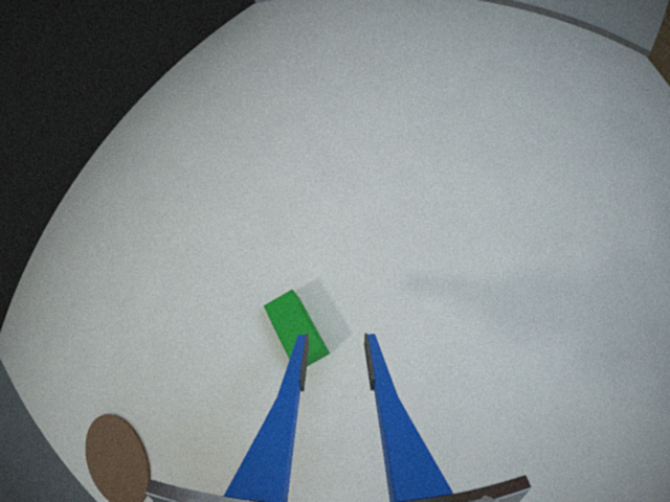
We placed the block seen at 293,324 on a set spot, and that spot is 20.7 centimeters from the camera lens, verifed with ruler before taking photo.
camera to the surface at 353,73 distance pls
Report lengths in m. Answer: The camera is 0.382 meters from the surface at 353,73.
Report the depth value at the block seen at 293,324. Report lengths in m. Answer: I'll go with the given 0.207 meters.
